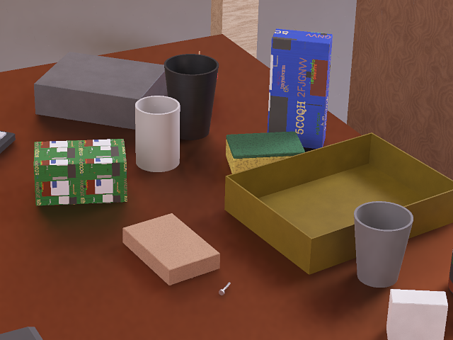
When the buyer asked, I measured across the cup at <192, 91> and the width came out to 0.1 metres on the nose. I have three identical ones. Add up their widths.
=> 0.3 metres
